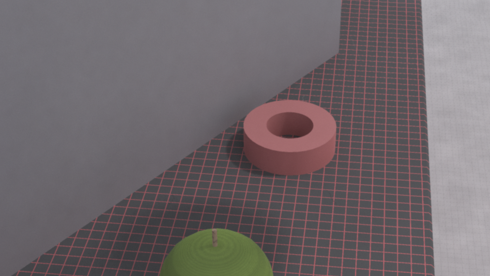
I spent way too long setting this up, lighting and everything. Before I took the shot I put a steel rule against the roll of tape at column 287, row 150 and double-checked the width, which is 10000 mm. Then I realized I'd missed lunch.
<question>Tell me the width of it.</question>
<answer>I think there's been a mix-up: it looks like 61 mm, not 10000 mm.</answer>
